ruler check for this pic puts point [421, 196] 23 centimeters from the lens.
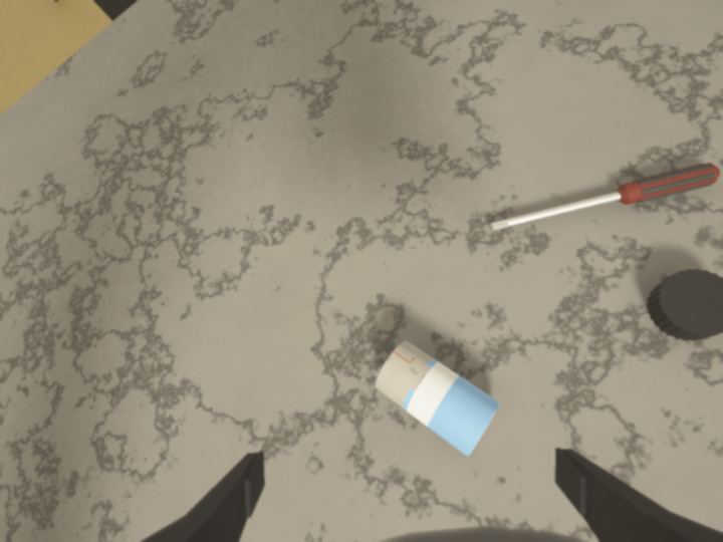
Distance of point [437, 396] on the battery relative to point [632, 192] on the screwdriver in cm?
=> 13.4 centimetres
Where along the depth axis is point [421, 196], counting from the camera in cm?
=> 23 centimetres
